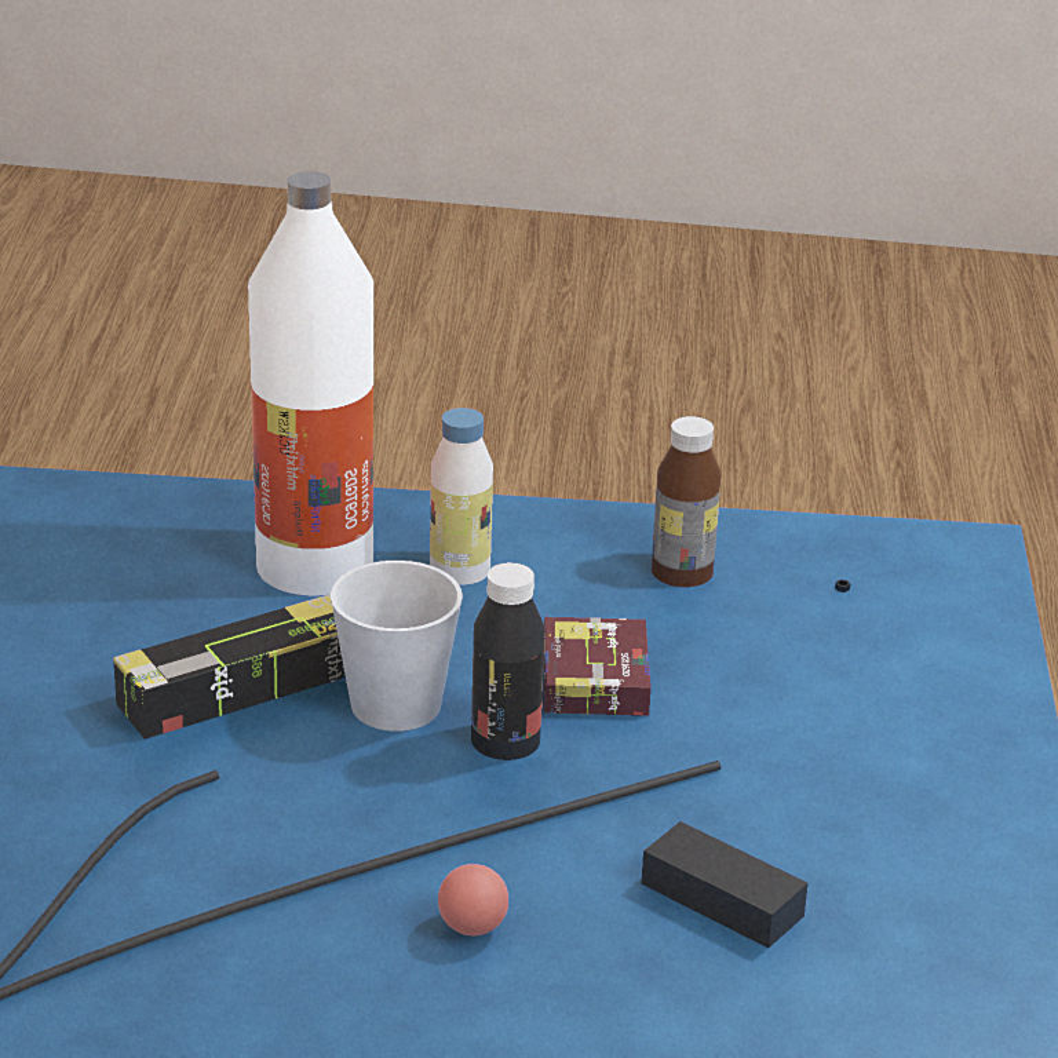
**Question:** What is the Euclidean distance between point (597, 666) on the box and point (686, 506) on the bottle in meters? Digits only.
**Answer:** 0.16

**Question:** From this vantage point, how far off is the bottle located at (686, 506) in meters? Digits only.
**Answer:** 1.85

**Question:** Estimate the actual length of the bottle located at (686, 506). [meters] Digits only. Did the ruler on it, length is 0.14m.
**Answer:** 0.14

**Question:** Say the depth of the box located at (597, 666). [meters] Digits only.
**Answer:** 1.91

